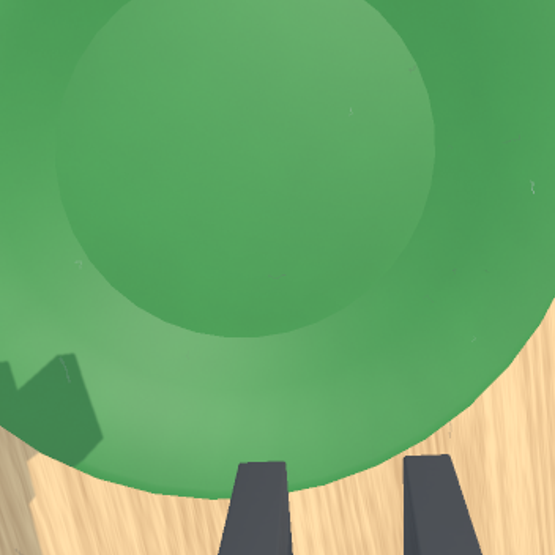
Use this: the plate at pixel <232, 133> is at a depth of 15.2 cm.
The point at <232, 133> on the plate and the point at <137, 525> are 9 cm apart.
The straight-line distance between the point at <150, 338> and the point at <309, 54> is 6.5 cm.
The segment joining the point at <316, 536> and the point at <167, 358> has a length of 6.2 cm.
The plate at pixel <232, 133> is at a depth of 15.2 cm.
